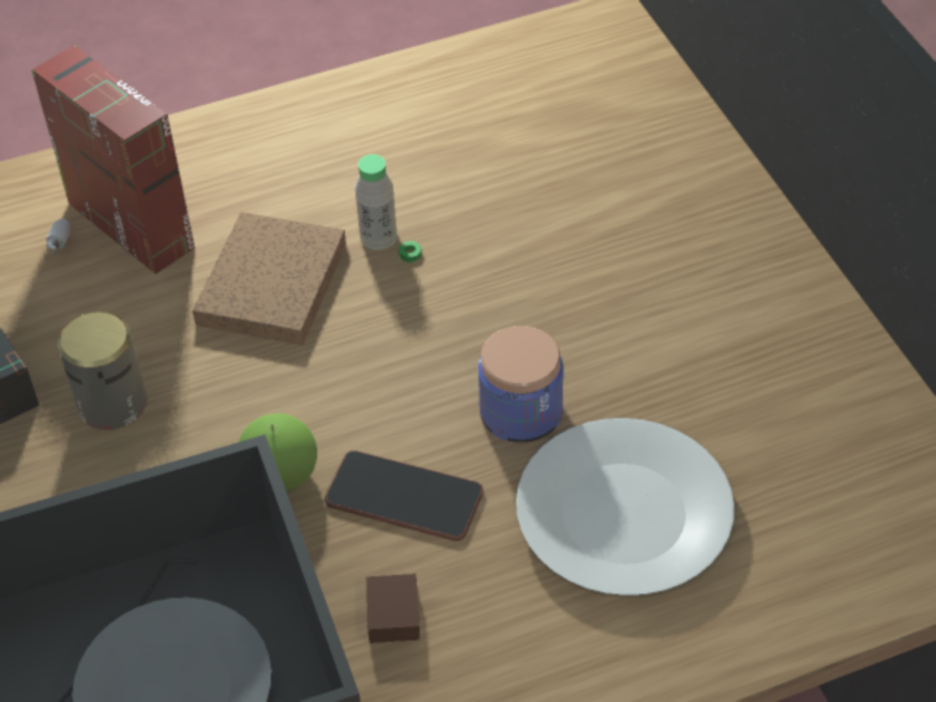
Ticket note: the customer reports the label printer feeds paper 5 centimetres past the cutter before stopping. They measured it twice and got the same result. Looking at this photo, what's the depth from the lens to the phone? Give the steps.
True span ≈ 14.9 cm
Edge pixels: (334, 476), (474, 513)
Apparent span = sqrt((474 - 334)^2 + (513 - 476)^2) = 145 px
Focal length ≈ 1770 px
Distance from the camera = focal length * true span / apparent span = 1770 * 14.9 / 145 = 181.9 cm
